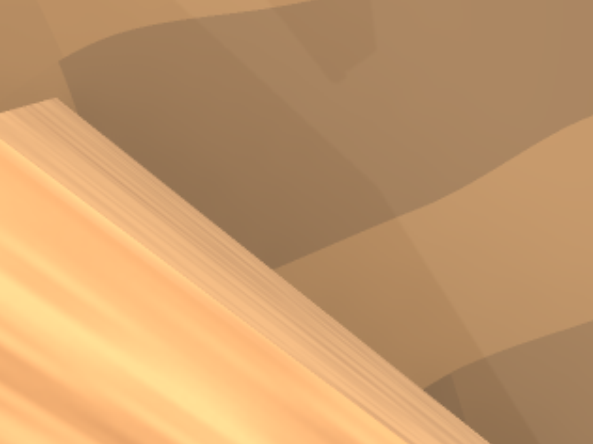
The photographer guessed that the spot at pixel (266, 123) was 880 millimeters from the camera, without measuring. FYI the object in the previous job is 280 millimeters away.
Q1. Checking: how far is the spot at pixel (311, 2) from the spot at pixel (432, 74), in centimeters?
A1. 1.8 centimetres

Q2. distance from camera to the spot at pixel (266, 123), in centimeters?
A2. 9.5 centimetres

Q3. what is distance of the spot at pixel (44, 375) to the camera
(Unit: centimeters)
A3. 6.4 centimetres

